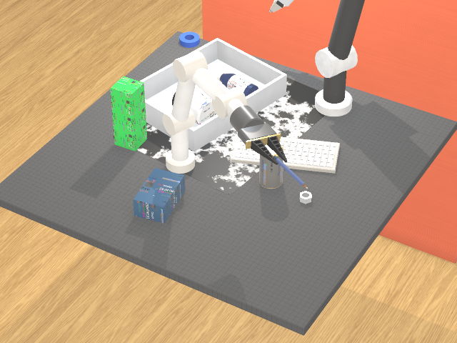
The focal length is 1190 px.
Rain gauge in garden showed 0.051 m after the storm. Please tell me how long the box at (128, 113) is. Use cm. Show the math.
Distance from the camera: about 342.7 cm
Endpoints: (126, 77), (131, 149)
Size in pixels = sqrt((131 - 126)^2 + (149 - 77)^2) = 72 px
Actual size = distance from the camera * size in pixels / focal length = 342.7 * 72 / 1190 = 20.7 cm
